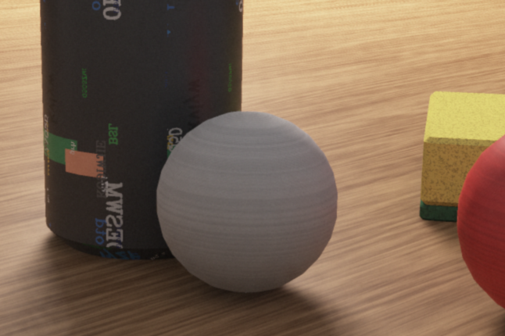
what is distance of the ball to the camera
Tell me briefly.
The ball has a depth from the camera of 13.1 inches.

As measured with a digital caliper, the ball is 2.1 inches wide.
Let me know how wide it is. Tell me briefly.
The ball measures 2.1 inches across.

